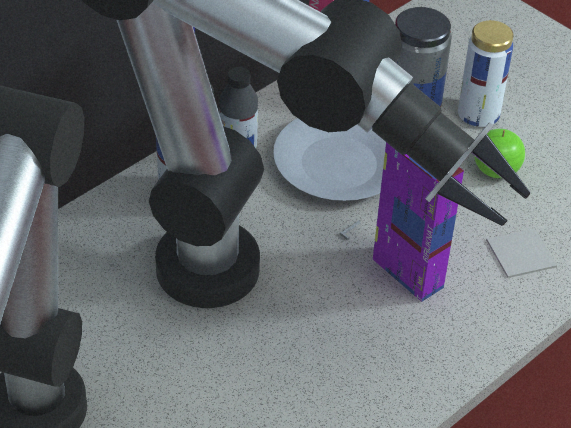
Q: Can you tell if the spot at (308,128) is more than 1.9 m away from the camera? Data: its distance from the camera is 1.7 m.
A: Nope.
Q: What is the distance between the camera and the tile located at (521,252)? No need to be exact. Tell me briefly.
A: The depth is 1.6 m.
